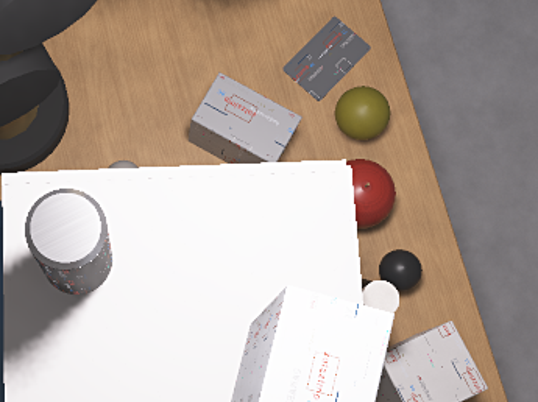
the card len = 84 millimetres.
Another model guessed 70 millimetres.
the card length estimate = 84 millimetres.
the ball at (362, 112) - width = 53 millimetres.
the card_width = 53 millimetres.
